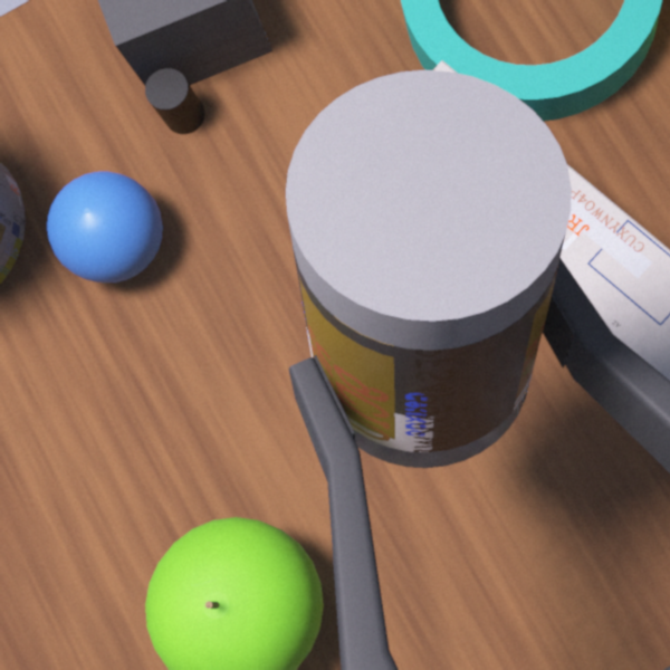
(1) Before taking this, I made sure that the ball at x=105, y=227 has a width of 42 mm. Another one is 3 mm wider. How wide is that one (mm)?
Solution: 45 mm
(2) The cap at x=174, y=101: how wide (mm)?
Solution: 16 mm
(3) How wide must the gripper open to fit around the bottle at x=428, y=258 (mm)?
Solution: 57 mm
